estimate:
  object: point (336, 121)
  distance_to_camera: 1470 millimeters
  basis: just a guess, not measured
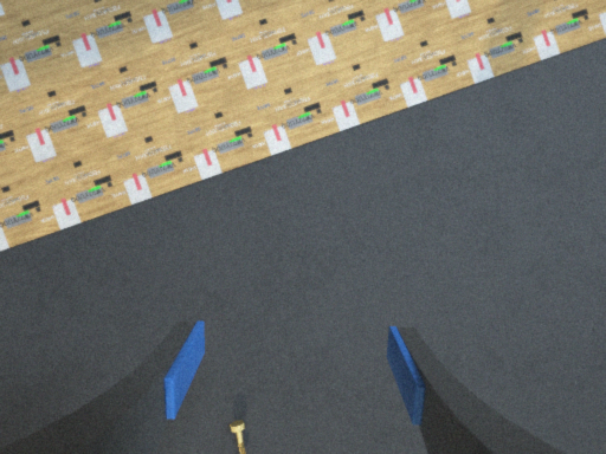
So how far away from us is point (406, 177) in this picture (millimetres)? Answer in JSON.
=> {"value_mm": 367}
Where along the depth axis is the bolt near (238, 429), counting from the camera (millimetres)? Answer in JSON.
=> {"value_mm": 350}
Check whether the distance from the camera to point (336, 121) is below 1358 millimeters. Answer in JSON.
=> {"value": true}
